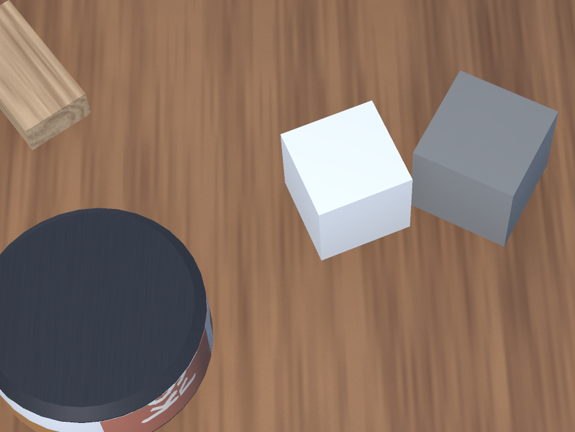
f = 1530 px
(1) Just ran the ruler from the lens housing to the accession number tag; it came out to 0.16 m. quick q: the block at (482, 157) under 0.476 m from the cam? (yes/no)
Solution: no
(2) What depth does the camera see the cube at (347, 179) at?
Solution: Around 0.57 m.
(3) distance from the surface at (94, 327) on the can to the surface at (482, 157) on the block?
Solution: The distance is about 0.156 m.
